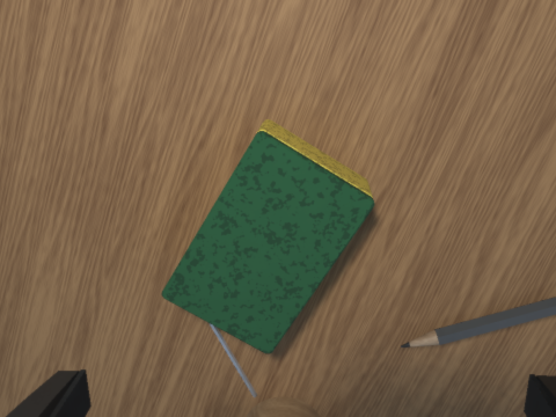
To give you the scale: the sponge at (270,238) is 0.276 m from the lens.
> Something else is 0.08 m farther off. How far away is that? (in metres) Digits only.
0.356
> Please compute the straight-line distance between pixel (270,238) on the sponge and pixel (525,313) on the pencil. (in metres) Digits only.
0.159
